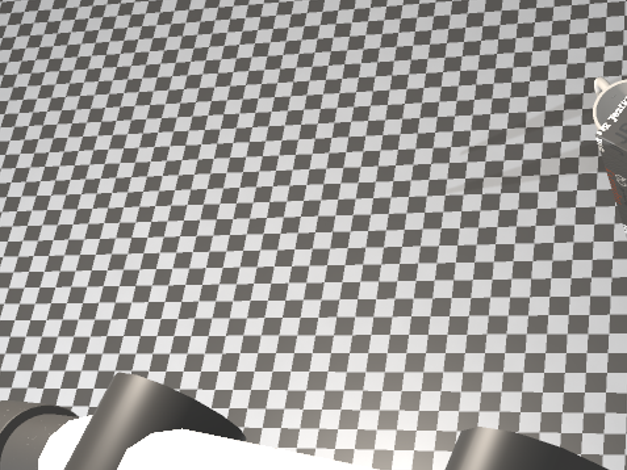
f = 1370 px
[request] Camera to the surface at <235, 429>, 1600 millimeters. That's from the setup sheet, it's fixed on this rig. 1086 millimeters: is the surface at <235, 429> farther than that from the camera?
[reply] yes
